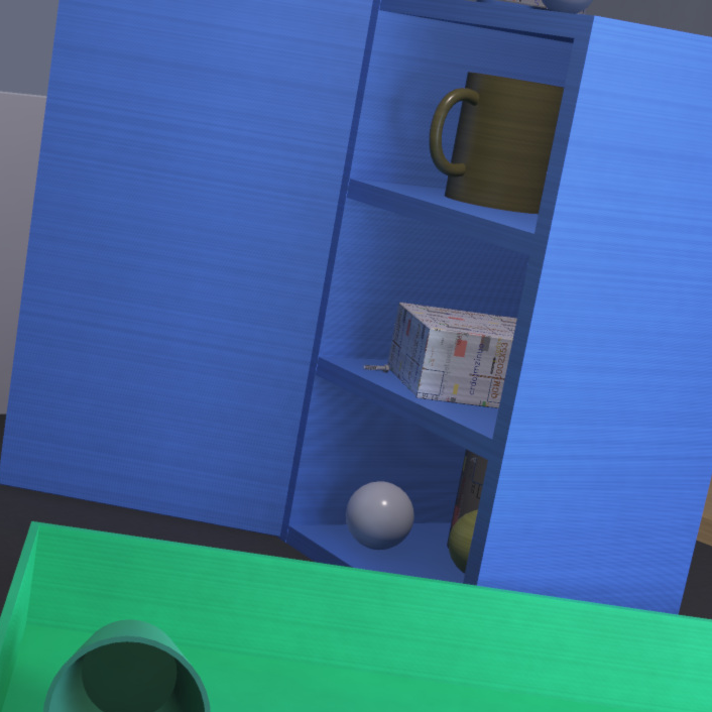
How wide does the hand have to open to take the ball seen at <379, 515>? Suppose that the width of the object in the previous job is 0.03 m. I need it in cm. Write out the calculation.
Distance ≈ 137.7 cm
Edge pixels: (346, 515), (412, 515)
Apparent span = 412 - 346 = 66 px
Focal length ≈ 1680 px
Real span = distance * apparent span / focal length = 137.7 * 66 / 1680 = 5.4 cm
